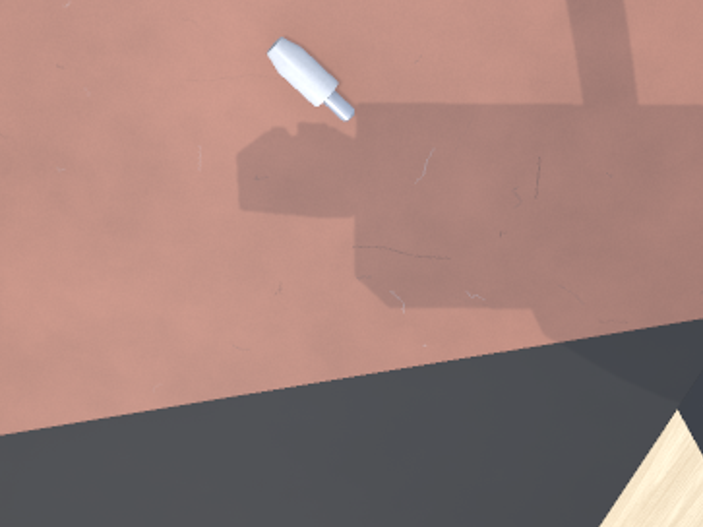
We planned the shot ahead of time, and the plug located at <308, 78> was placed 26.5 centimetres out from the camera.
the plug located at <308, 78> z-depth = 26.5 centimetres
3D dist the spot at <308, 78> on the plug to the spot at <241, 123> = 3.3 centimetres
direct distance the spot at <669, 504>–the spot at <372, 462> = 143.8 centimetres
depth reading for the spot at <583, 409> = 34.6 centimetres
